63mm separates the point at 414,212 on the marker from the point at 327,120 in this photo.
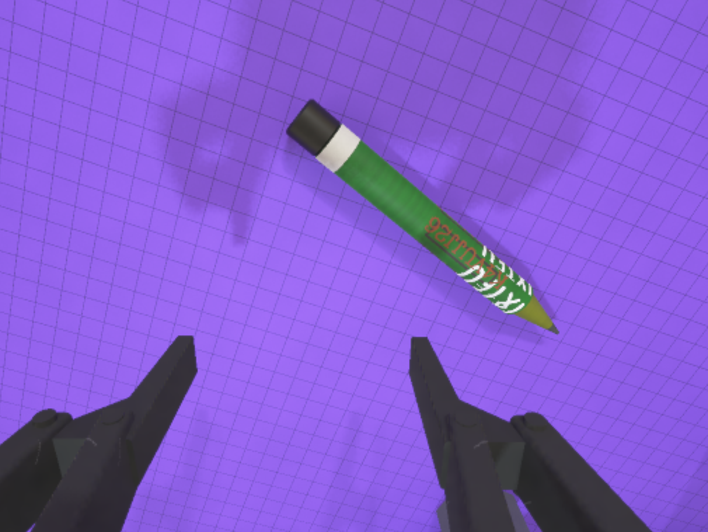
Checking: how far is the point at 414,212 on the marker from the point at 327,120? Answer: 63mm
